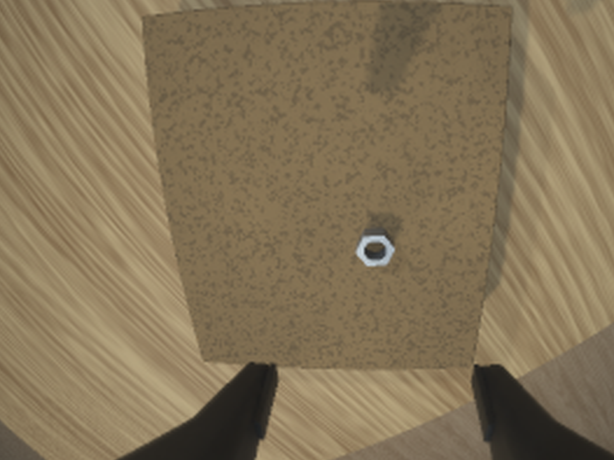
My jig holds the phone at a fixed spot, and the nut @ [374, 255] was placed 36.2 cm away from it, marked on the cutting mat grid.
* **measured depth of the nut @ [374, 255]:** 36.2 cm
